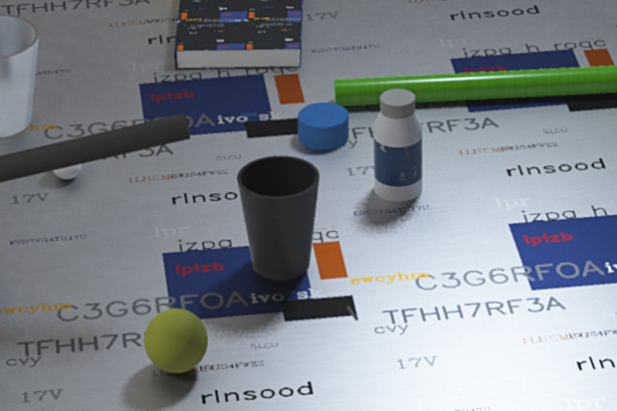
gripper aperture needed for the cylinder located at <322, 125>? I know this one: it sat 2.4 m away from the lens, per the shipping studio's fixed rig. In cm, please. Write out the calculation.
Distance from the camera = 240.0 cm, as given
Opposite edges: (298, 126), (348, 126)
Size in pixels = 348 - 298 = 50 px
Focal length ≈ 2680 px
Physical size = distance from the camera · size in pixels / focal length = 240.0 · 50 / 2680 = 4.5 cm
